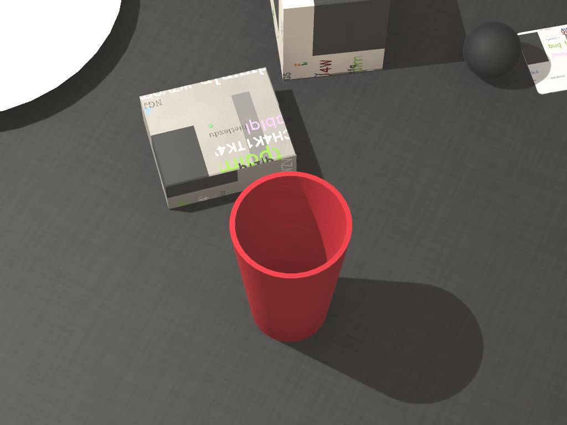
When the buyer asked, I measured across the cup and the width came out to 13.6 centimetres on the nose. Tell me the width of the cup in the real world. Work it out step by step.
Real size ≈ 13.6 cm, as given
There's nothing to calculate: the width is 13.6 cm.
